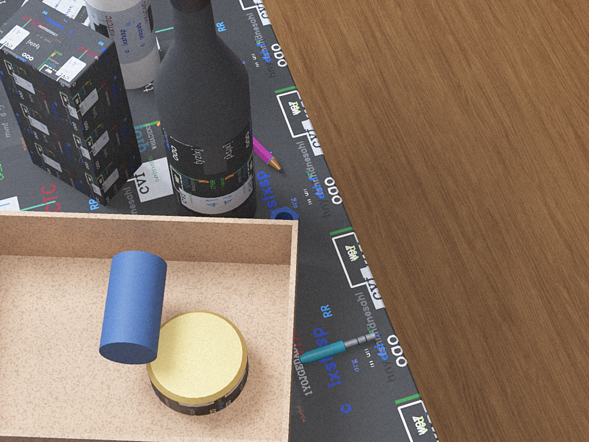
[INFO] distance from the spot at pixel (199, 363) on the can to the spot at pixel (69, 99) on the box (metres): 0.241
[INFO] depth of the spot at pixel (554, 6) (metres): 2.366
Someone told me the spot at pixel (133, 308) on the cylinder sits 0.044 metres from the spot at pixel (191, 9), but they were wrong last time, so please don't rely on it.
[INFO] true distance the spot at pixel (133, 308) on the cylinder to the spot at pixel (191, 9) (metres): 0.253
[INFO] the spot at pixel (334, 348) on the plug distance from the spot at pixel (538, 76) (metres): 1.486
